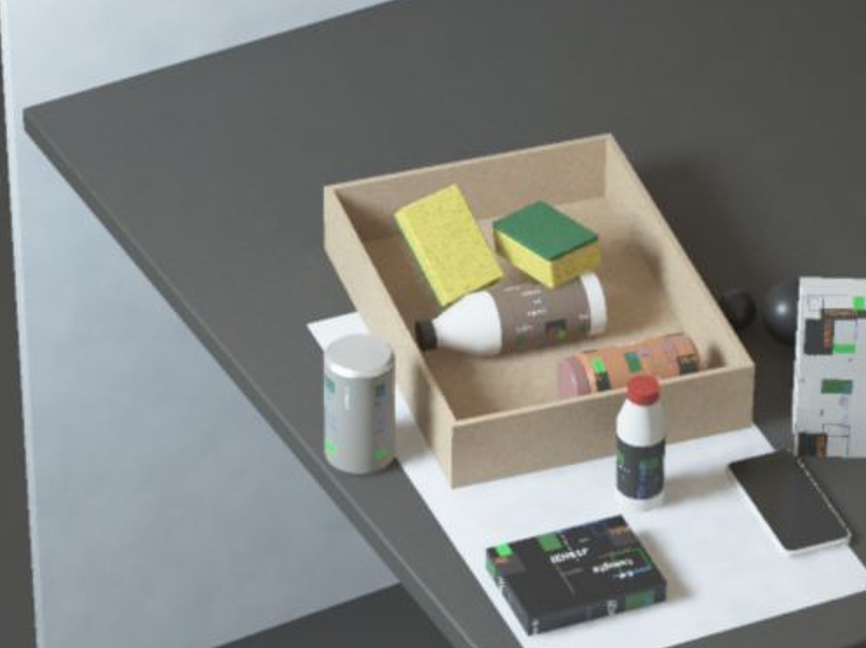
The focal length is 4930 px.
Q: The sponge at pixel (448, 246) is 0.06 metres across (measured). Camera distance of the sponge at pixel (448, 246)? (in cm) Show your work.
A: Physical size ≈ 6.0 cm, as given
Opposite edges: (416, 262), (480, 229)
Size in the image = √((480 − 416)² + (262 − 229)²) = 72 px
Distance = focal length × physical size ÷ size in the image = 4930 × 6.0 ÷ 72 = 410.8 cm
